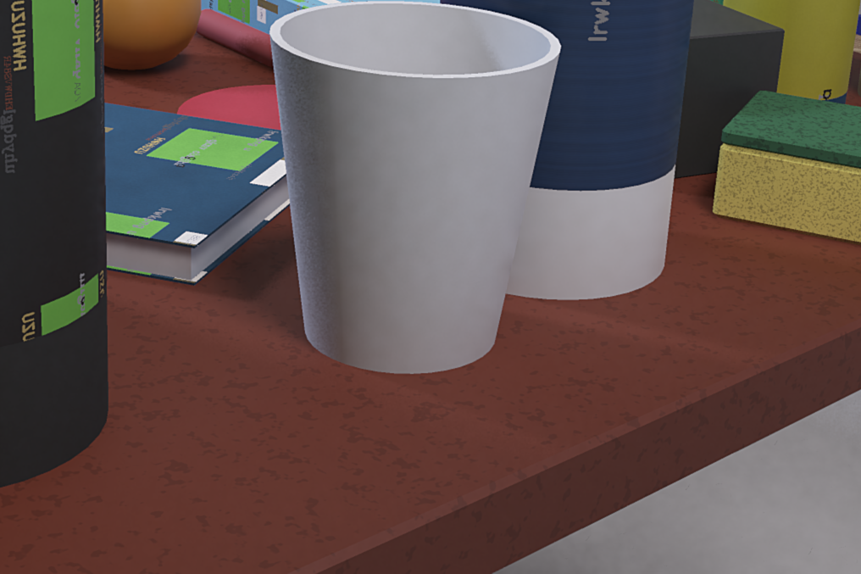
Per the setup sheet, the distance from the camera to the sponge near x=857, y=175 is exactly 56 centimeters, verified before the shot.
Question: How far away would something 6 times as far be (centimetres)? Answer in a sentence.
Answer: It works out to 336 cm.

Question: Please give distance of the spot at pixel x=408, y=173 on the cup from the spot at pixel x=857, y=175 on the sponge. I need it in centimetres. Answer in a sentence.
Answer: I get 19.9 cm.

